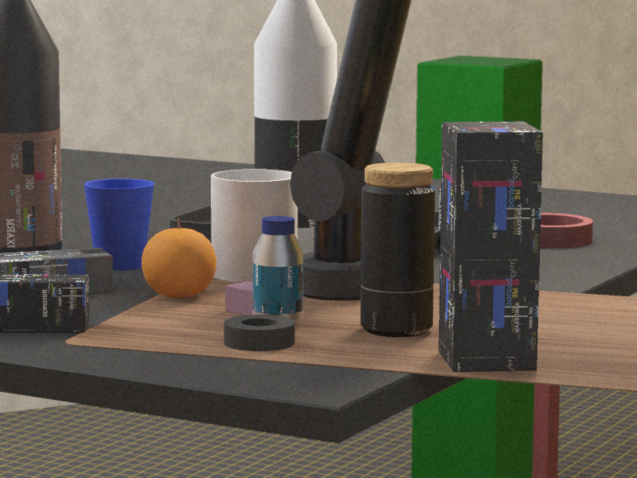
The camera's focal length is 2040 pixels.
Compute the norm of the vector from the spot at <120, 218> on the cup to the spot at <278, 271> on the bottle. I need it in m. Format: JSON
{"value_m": 0.33}
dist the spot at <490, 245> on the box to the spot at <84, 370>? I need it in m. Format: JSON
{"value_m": 0.35}
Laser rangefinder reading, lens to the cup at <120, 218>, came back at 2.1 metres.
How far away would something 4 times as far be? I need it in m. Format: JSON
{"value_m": 8.4}
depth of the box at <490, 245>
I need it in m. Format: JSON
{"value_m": 1.67}
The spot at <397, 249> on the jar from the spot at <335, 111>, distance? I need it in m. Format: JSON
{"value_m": 0.21}
